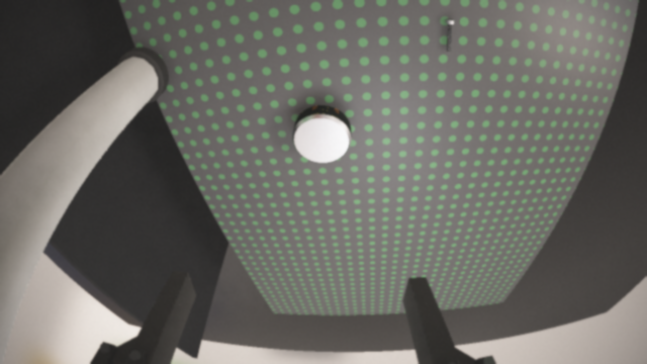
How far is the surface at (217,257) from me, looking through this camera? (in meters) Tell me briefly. Roughly 1.123 m.
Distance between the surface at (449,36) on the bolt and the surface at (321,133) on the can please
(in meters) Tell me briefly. Roughly 0.218 m in a straight line.
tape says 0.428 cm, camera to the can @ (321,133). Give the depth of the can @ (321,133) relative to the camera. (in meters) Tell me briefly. I think there's been a mix-up: it looks like 0.428 m, not 0.428 cm.
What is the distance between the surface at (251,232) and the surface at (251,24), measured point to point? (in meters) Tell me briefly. Around 0.437 m, point to point.
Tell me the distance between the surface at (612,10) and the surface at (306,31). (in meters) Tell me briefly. 0.462 m
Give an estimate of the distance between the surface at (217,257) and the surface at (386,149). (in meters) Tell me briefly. Straight line: 0.887 m.
